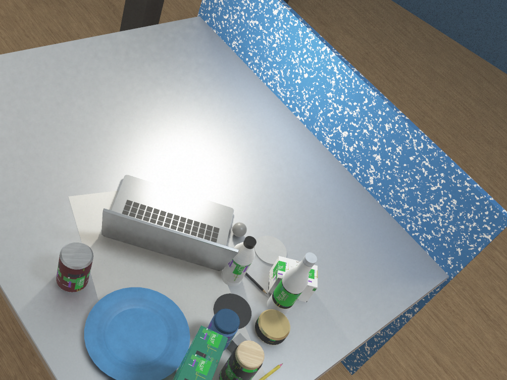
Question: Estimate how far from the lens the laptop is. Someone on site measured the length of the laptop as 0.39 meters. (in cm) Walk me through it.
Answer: Real size = 39.0 cm (from the question)
Edge pixels: (113, 204), (227, 239)
Size in pixels = sqrt((227 - 113)**2 + (239 - 204)**2) = 119 px
Focal length ~ 600 px
Depth = focal length * real size / size in pixels = 600 * 39.0 / 119 = 196.6 cm
